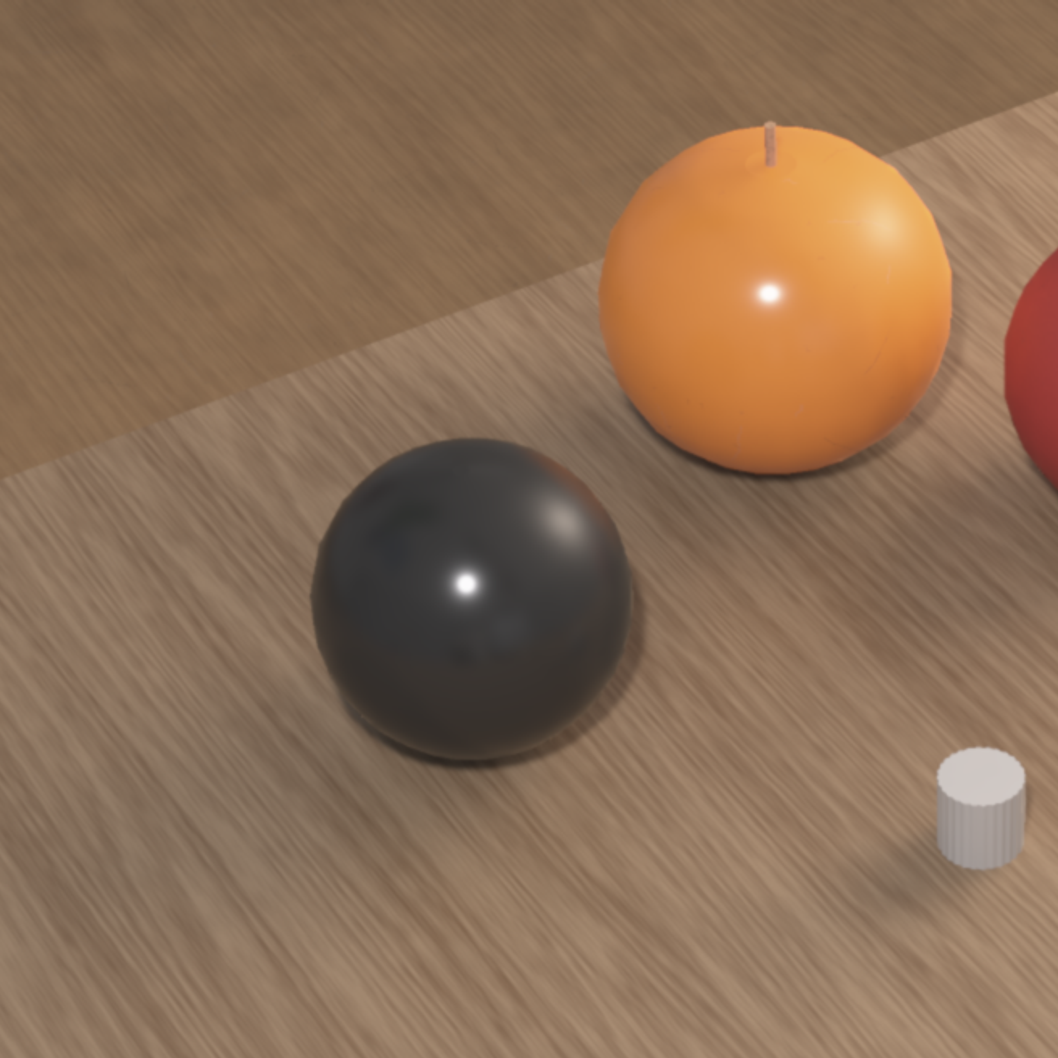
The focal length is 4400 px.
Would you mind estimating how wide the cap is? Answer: About 0.7 inches.
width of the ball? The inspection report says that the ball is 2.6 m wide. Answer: I think there's been a mix-up: it looks like 2.6 inches, not 2.6 m.
